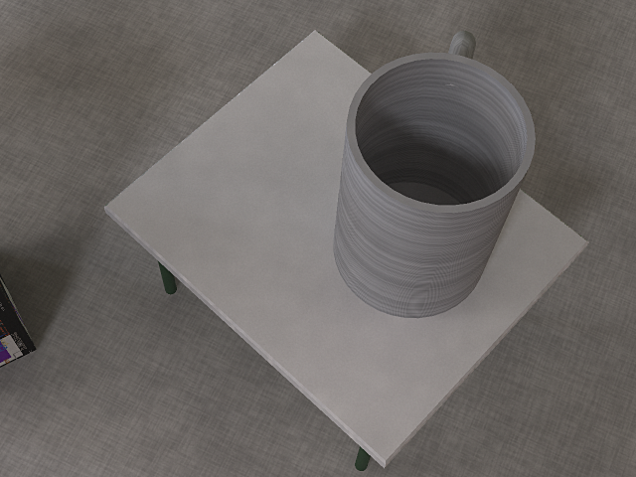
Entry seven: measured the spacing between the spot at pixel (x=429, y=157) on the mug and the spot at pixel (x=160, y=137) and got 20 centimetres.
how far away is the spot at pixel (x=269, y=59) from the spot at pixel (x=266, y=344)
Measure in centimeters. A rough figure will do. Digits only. 24
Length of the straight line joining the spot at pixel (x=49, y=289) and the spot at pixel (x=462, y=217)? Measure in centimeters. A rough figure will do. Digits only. 27
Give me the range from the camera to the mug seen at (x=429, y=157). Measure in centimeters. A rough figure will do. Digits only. 45
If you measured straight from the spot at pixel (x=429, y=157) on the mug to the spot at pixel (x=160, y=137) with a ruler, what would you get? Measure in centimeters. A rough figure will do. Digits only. 20
